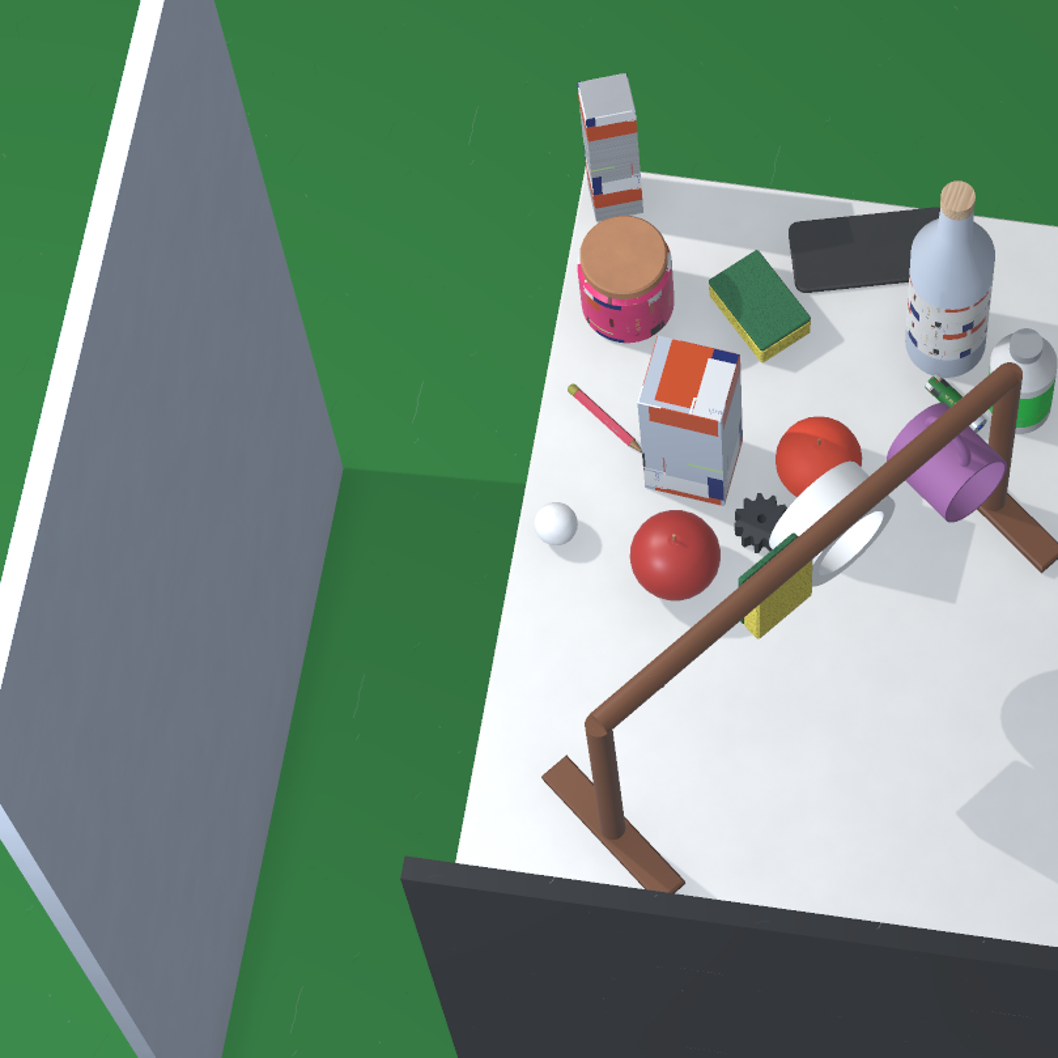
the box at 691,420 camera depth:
341 centimeters
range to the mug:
333 centimeters
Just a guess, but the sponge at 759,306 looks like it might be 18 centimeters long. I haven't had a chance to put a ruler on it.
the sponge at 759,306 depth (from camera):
362 centimeters
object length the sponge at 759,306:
10 centimeters
